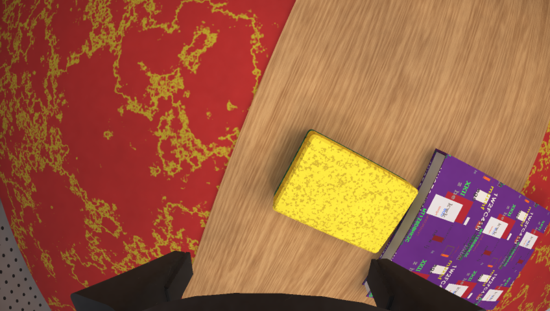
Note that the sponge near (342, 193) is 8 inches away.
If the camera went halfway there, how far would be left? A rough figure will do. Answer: 4 inches
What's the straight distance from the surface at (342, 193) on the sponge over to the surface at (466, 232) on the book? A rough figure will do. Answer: 6 inches
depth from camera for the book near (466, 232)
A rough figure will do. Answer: 9 inches
